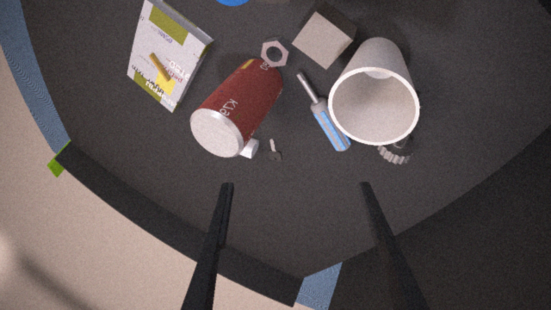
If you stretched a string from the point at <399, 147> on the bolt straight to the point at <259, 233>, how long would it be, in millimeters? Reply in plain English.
Straight-line distance, the point at <399, 147> on the bolt to the point at <259, 233>: 527 mm.
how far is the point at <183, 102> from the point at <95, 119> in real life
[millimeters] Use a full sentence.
Taking depth into account, the point at <95, 119> and the point at <183, 102> are 434 mm apart.
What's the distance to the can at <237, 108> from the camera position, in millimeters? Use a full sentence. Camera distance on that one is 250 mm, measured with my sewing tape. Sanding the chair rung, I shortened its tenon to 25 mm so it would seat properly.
The scene depth at the can at <237, 108> is 250 mm.
